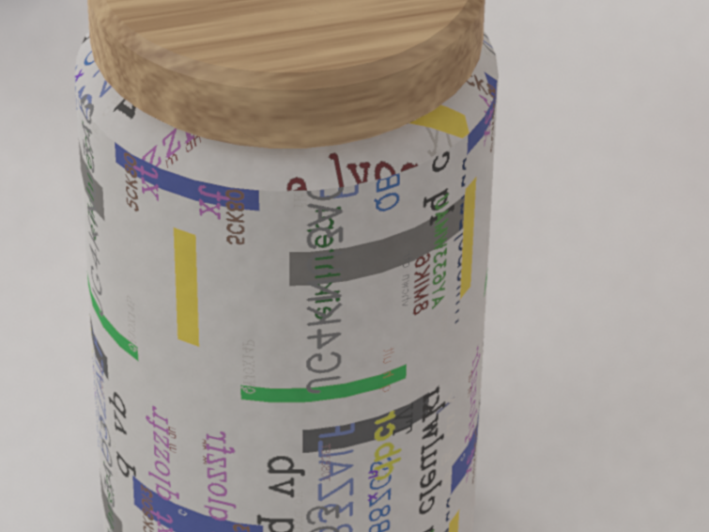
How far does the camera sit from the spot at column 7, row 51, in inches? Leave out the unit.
26.2
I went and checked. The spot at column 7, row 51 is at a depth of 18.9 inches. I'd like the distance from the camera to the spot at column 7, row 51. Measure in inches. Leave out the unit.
18.9
